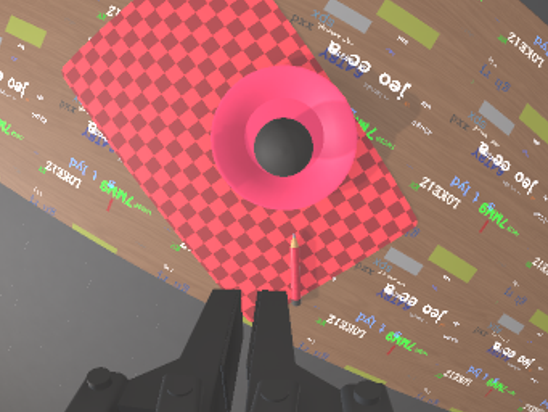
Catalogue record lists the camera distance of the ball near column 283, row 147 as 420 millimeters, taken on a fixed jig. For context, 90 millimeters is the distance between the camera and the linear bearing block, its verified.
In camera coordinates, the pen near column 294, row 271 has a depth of 525 millimeters.
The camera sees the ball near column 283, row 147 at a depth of 420 millimeters.
